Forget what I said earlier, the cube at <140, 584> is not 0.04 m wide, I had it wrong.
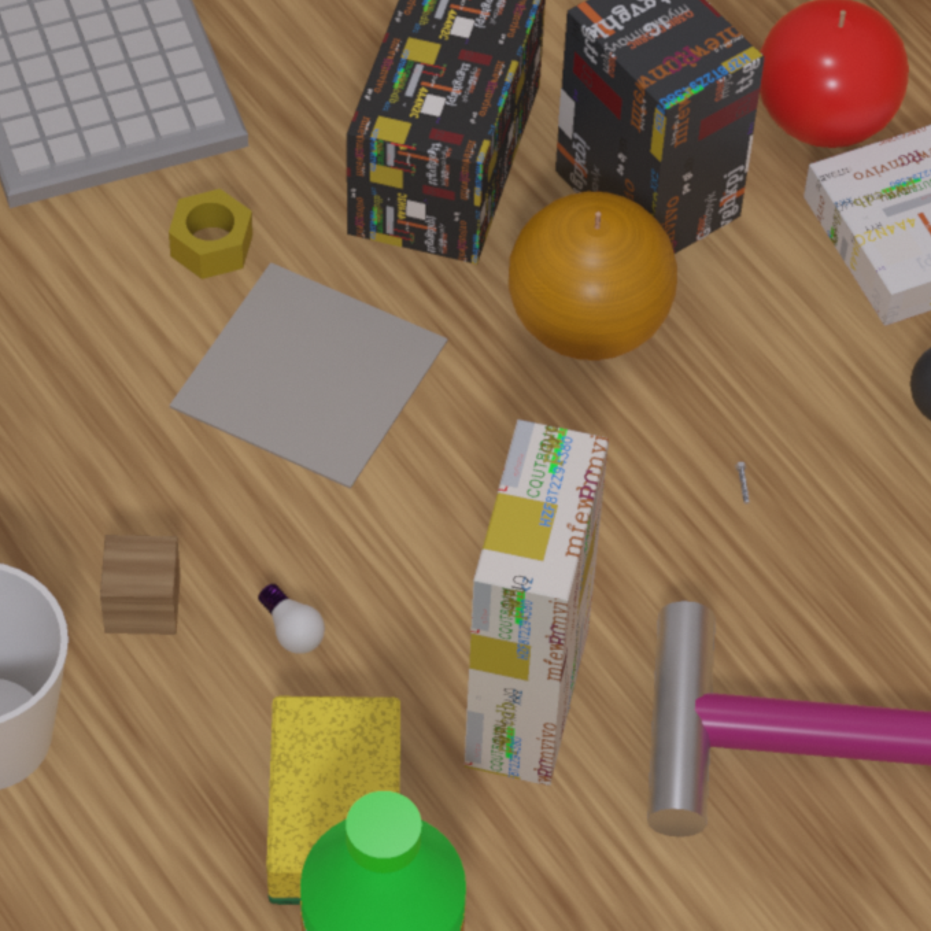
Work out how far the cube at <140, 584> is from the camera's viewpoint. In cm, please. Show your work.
Actual size ≈ 3.6 cm
Edge pixels: (102, 583), (178, 586)
Size in the image = √((178 - 102)² + (586 - 583)²) = 76 px
Focal length ≈ 3250 px
Distance from the camera = focal length · actual size / size in the image = 3250 · 3.6 / 76 = 153.9 cm
